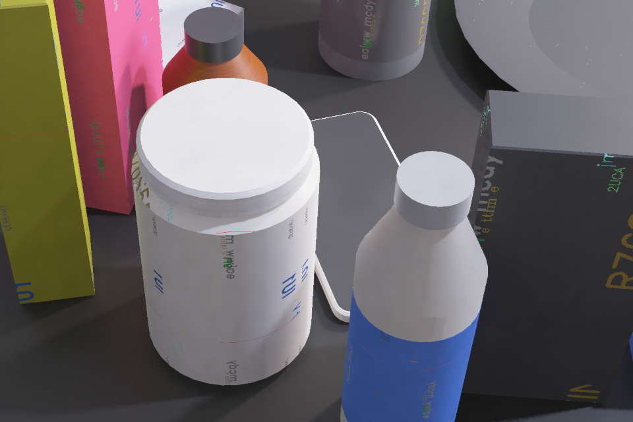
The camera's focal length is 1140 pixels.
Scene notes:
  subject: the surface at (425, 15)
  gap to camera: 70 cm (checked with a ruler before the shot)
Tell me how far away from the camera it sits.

70 cm

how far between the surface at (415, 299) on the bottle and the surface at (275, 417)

13 cm

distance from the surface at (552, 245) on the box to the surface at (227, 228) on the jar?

14 cm

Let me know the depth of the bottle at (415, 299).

44 cm

